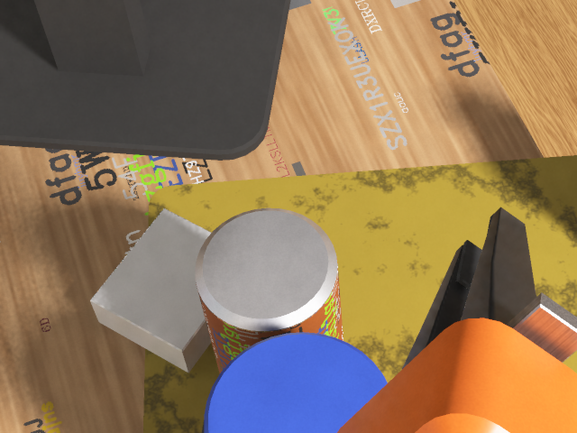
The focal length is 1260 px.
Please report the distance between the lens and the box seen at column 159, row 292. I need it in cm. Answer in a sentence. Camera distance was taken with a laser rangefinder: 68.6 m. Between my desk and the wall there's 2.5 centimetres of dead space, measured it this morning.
I think there's been a mix-up: it looks like 68.6 centimetres, not 68.6 m.
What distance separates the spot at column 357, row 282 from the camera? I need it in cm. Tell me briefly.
Estimated at 71.1 centimetres.
